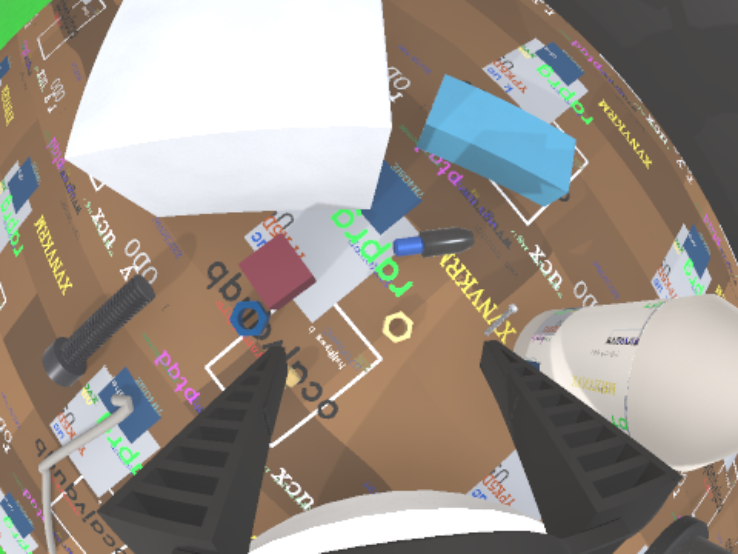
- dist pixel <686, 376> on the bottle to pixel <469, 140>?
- Measured point to point, pixel <686, 376> on the bottle and pixel <469, 140> are 13.6cm apart.
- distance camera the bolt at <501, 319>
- The camera is separated from the bolt at <501, 319> by 17.3cm.
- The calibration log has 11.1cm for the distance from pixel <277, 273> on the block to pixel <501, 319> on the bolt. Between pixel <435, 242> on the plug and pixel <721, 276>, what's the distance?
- Straight-line distance, pixel <435, 242> on the plug to pixel <721, 276>: 26.7cm.
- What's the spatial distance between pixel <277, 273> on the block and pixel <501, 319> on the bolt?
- Measured point to point, pixel <277, 273> on the block and pixel <501, 319> on the bolt are 11.1cm apart.
